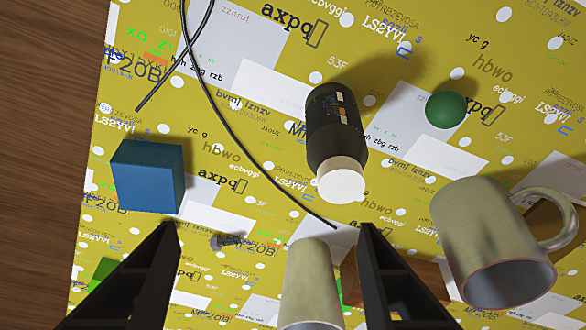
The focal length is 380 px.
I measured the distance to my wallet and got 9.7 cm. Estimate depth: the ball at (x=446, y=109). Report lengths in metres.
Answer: 0.285
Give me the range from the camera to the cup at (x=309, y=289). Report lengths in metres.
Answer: 0.364
